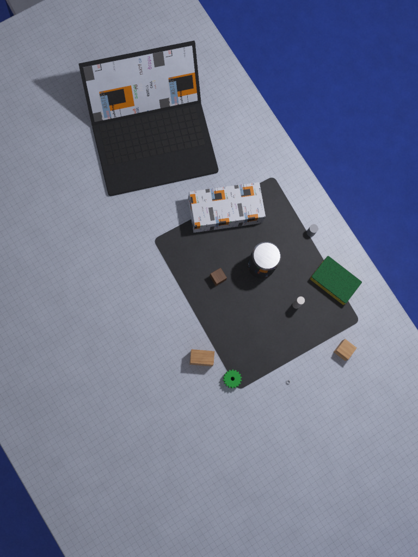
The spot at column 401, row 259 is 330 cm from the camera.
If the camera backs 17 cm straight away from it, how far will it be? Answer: That comes to 347 cm.
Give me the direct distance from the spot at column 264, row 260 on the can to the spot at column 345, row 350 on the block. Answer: 34 cm
